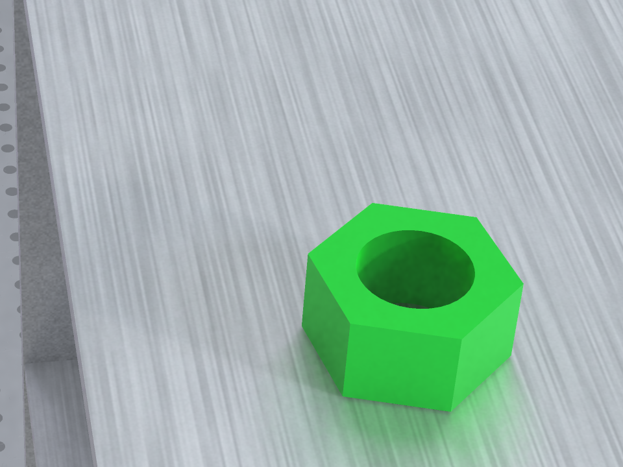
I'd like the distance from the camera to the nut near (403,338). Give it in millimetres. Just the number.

424

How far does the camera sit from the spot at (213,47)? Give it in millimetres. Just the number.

528

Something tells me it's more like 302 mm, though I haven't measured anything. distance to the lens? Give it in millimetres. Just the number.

528

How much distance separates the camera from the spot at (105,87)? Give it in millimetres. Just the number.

512

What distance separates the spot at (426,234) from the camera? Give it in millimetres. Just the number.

447

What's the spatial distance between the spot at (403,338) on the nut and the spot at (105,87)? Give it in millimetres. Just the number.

124

